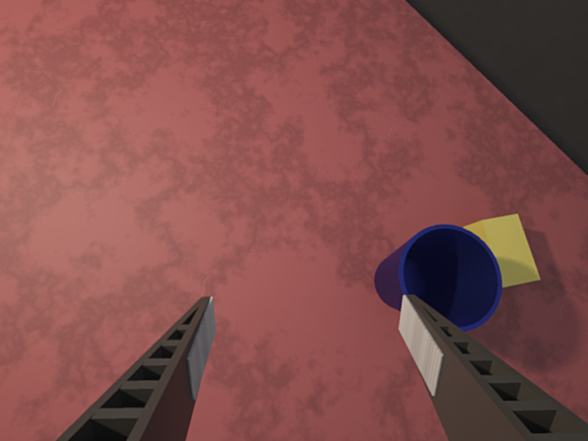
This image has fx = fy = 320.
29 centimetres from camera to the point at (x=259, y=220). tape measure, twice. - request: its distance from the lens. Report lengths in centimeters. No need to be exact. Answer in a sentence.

The point at (x=259, y=220) sits 29 centimetres from the camera.

